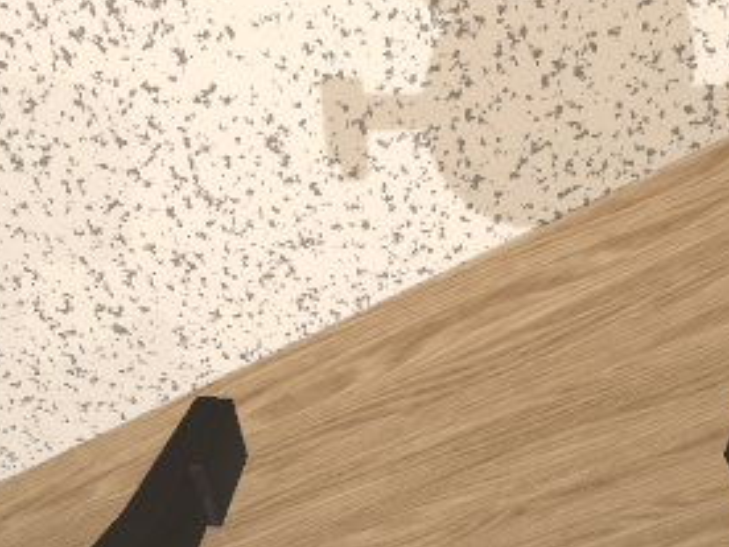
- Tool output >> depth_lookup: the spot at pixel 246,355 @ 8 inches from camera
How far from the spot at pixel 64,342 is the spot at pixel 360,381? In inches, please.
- 33.2 inches
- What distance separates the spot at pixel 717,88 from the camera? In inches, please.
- 6.1 inches
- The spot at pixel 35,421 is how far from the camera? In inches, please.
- 8.8 inches
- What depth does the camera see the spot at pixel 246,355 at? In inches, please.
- 8 inches
